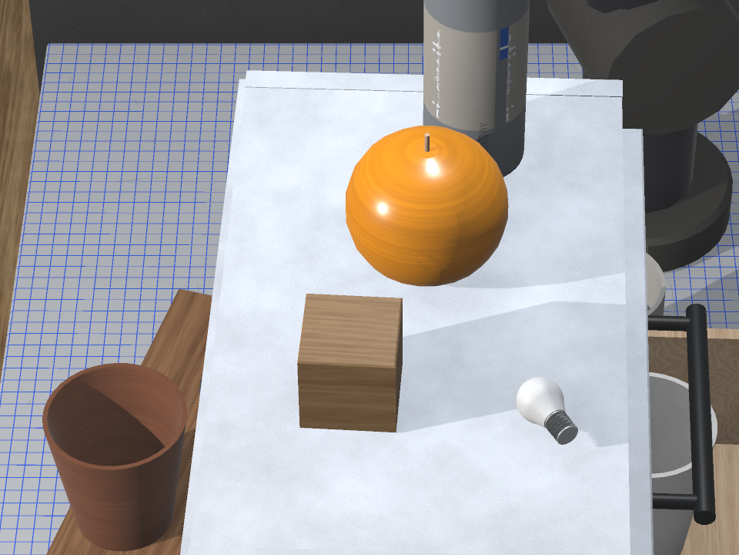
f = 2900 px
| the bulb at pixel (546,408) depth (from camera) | 4.5 feet |
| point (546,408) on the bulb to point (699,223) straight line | 2.2 feet |
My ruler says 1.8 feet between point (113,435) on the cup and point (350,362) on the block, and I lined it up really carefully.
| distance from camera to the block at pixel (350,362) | 4.5 feet |
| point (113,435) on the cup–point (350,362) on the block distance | 1.8 feet |
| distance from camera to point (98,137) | 7 feet |
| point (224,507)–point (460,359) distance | 0.5 feet |
